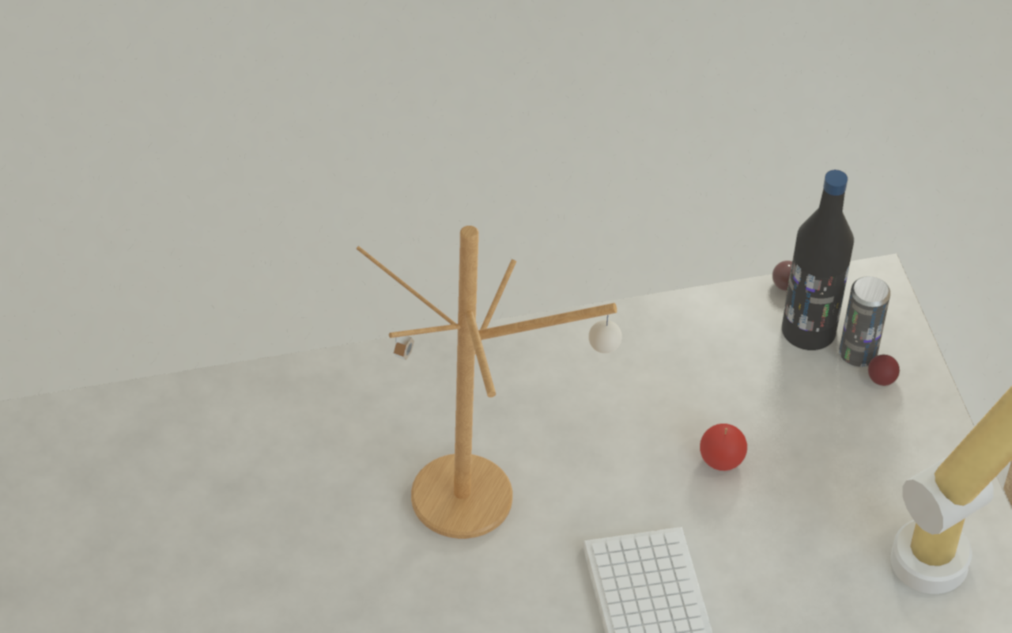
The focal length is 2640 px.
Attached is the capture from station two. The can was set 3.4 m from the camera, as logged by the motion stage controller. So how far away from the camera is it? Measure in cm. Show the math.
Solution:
Distance from the camera = 340.0 cm (your figure)
No estimate is needed, so the answer is 340.0 cm.
